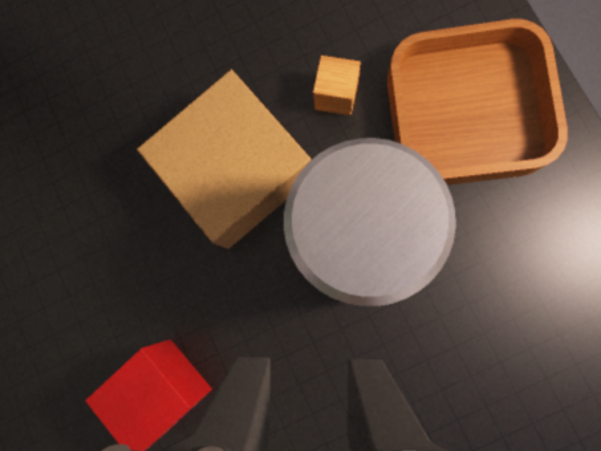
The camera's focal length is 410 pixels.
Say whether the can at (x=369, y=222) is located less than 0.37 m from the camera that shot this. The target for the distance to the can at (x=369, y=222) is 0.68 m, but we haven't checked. Yes.
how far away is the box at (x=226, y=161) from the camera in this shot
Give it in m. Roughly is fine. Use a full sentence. The distance from the camera to the box at (x=226, y=161) is 0.26 m.
